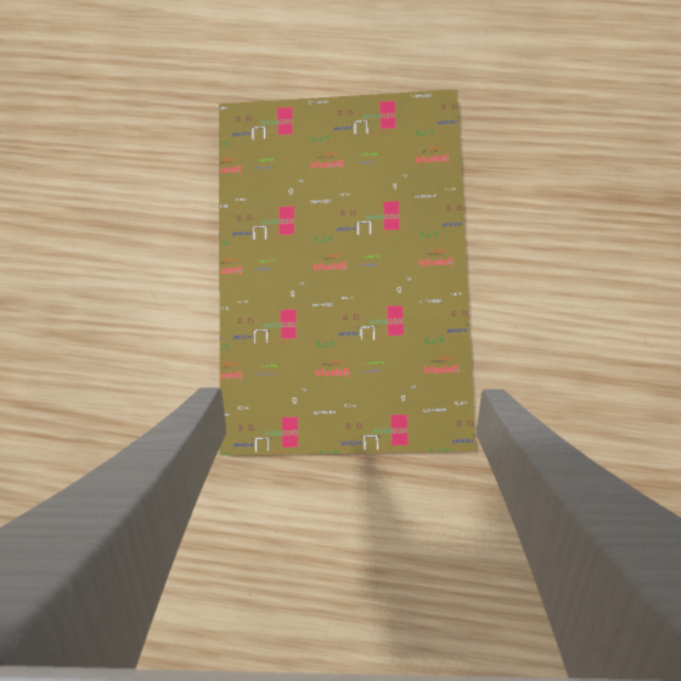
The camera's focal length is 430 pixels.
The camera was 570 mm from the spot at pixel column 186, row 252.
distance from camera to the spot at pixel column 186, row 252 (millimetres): 570
